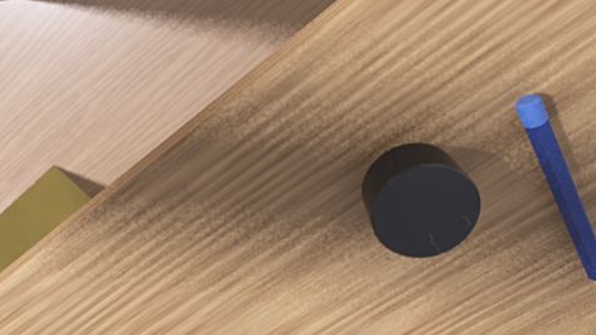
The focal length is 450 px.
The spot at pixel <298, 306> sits 20.2 cm from the camera.
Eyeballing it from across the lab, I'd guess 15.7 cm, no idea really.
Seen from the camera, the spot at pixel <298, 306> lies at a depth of 20.2 cm.
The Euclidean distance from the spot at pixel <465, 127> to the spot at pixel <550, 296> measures 9.4 cm.
